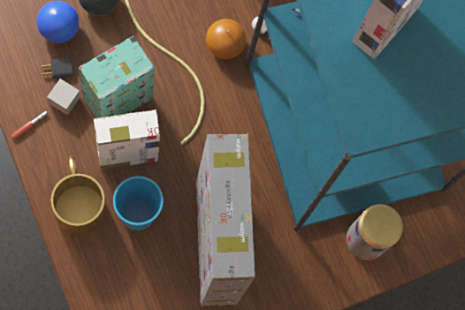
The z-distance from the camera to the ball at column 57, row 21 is 1.89 m.
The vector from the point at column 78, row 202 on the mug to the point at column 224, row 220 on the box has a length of 0.37 m.
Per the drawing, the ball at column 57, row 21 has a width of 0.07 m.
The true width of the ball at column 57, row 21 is 0.07 m.
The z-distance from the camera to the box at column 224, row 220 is 1.7 m.
